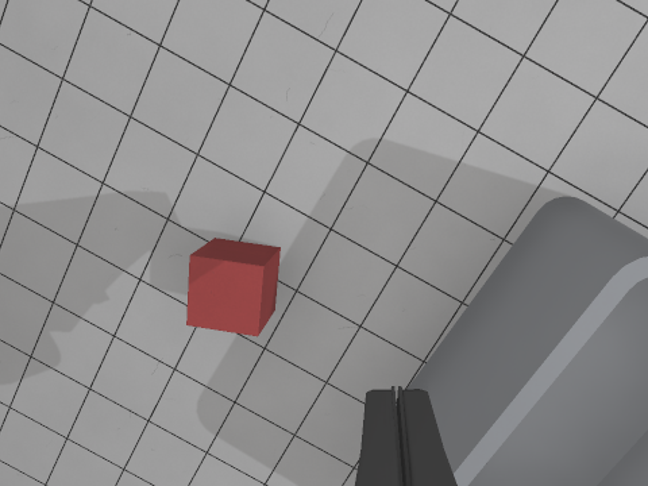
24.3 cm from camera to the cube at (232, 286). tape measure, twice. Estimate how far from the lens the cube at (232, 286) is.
24.3 cm
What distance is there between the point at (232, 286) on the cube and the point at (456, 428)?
10.8 cm
